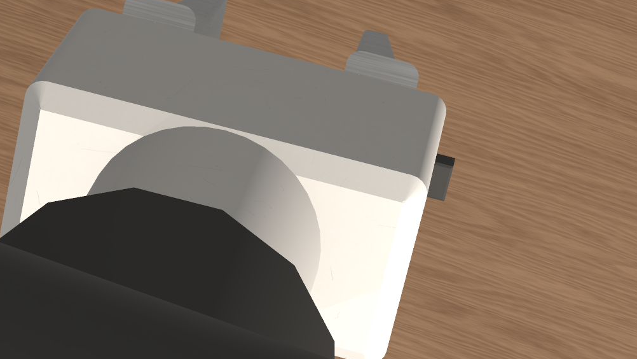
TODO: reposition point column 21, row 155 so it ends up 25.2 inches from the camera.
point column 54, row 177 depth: 18.1 inches
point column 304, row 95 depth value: 18.9 inches
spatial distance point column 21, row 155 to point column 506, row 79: 43.3 inches
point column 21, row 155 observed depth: 18.2 inches
